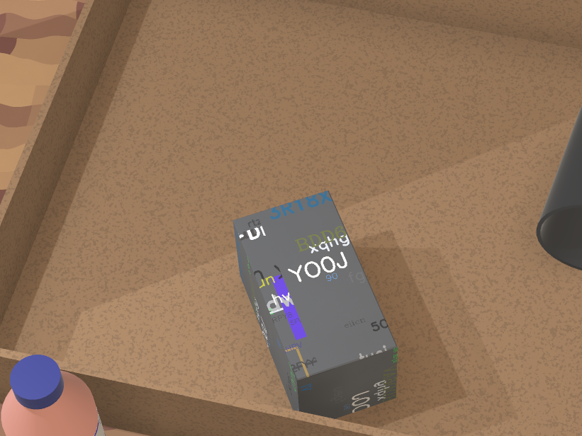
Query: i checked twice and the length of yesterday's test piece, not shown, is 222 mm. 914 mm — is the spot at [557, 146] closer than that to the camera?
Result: no
